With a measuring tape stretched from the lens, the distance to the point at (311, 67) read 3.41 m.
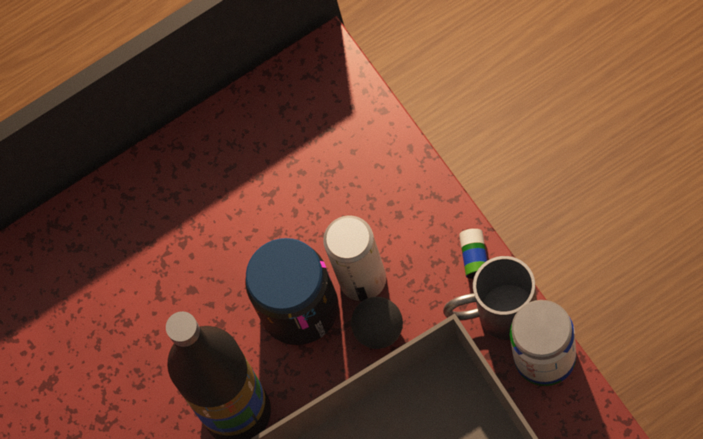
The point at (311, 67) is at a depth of 3.41 m.
